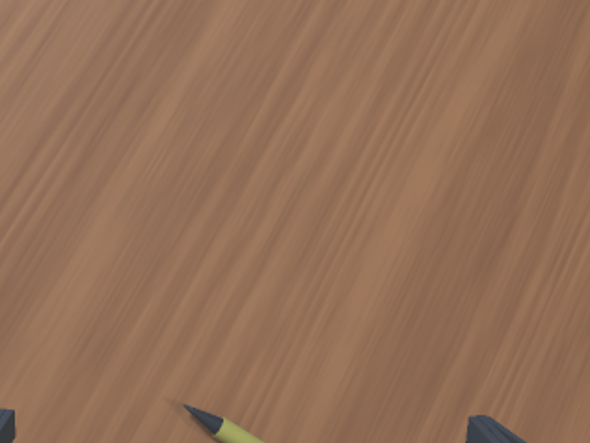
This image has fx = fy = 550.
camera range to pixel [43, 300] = 20.1 cm
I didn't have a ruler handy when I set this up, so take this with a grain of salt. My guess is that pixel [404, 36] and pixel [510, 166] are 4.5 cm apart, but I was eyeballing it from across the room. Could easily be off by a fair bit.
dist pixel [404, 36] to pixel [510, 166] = 7.8 cm
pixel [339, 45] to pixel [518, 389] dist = 17.2 cm
